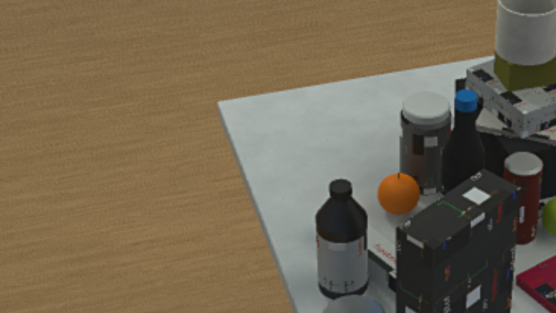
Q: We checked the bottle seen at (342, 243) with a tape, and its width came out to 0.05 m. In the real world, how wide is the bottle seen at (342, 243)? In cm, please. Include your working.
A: Physical span ≈ 5.0 cm (from the question)
No estimate is needed, so the answer is 5.0 cm.
